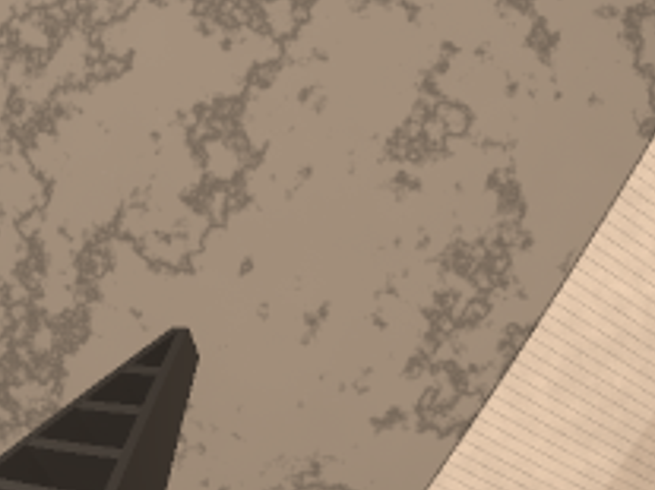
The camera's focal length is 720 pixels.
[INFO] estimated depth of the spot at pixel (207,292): 25 cm.
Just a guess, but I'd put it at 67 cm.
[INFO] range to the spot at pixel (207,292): 25 cm.
